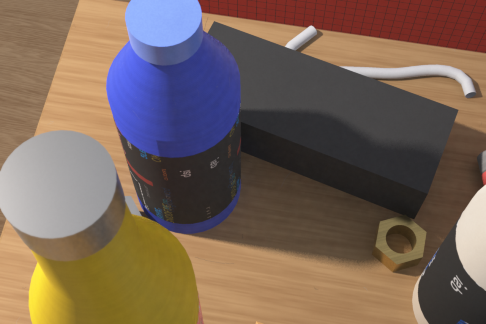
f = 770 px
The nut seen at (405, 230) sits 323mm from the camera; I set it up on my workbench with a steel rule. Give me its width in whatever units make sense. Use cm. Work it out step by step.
Depth ≈ 32.3 cm, as given
Opposite edges: (374, 239), (423, 248)
Span in pixels = sqrt((423 - 374)^2 + (248 - 239)^2) = 50 px
Physical span = depth * span in pixels / focal length = 32.3 * 50 / 770 = 2.1 cm
